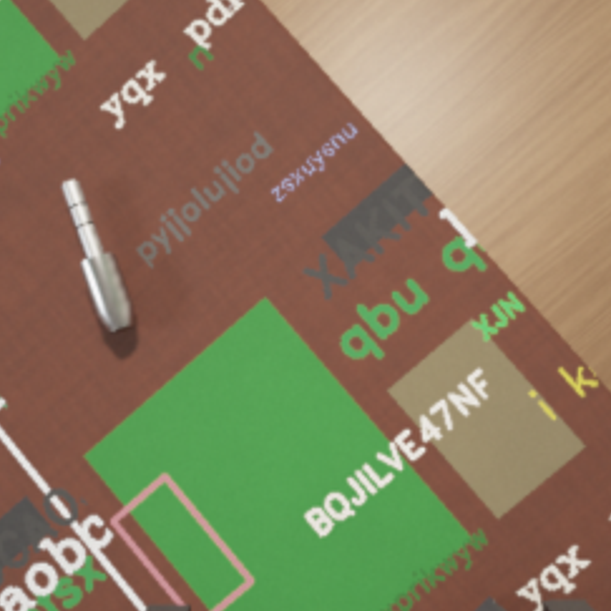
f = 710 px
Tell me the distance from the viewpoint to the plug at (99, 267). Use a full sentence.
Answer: The distance between the lens and the plug at (99, 267) is 247 millimeters.
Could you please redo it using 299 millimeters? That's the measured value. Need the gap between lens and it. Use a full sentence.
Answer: The camera sees the plug at (99, 267) at a depth of 299 millimeters.
